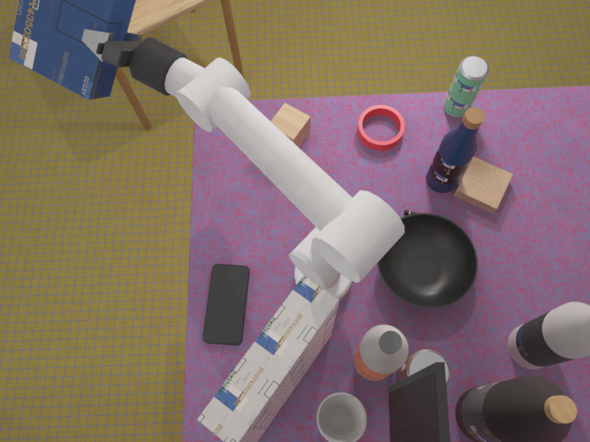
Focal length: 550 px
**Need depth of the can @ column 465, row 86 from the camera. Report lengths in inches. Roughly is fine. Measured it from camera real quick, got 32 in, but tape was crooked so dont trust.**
40 in

